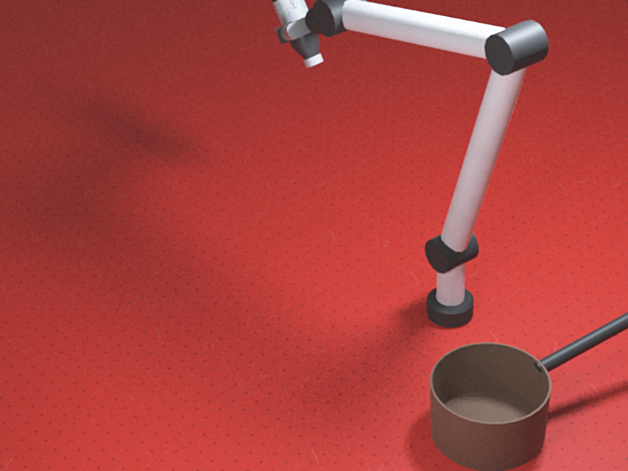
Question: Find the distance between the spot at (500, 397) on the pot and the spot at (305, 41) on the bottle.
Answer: 0.66 metres

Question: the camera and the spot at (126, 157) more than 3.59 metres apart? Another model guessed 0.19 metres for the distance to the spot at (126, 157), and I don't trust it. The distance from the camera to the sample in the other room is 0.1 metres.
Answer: No

